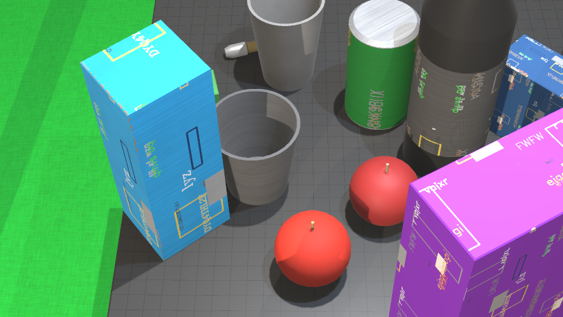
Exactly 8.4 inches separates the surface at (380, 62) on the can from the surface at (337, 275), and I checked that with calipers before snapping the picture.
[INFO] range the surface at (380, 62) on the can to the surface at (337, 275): 8.4 inches.
